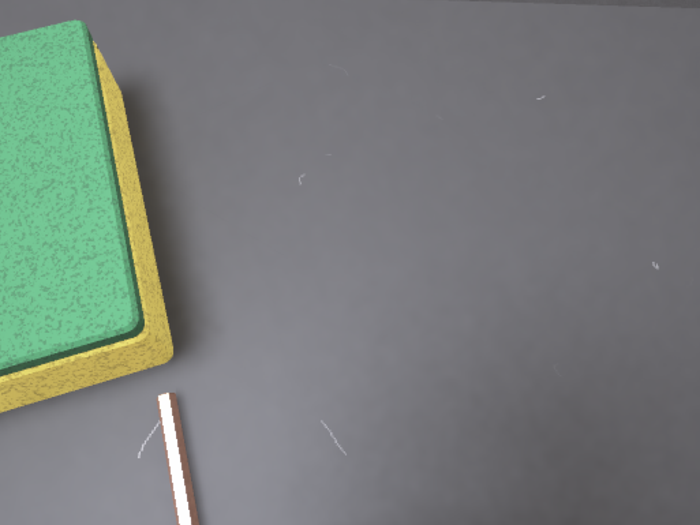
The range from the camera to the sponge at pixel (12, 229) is 123 millimetres.
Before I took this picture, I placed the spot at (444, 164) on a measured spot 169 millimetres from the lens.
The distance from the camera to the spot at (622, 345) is 145 millimetres.
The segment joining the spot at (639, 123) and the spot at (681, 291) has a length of 57 millimetres.
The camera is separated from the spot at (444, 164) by 169 millimetres.
